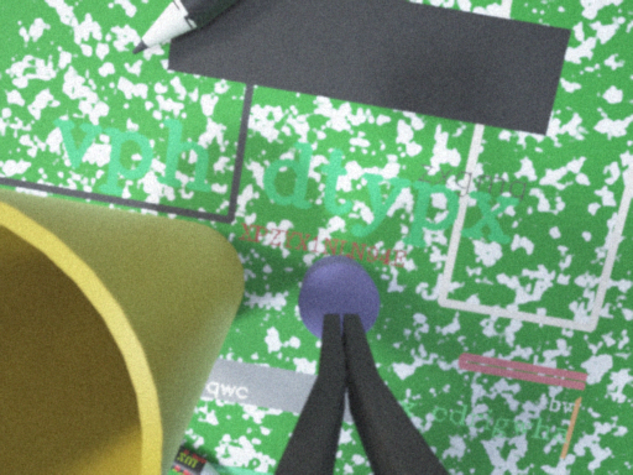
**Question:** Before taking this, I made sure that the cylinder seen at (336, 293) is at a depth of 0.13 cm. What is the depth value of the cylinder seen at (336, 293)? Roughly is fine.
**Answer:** Roughly 0.13 metres. The 0.13 cm figure must have the wrong number or unit.

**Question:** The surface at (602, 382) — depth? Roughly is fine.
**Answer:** It's 0.15 metres away.

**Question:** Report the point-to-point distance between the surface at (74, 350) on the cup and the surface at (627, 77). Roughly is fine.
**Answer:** ~0.25 metres

